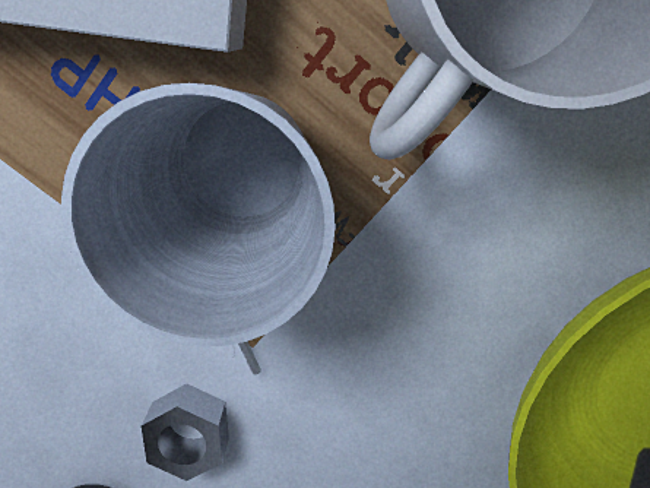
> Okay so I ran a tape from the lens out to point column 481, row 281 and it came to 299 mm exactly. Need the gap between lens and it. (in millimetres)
The depth is 299 mm.
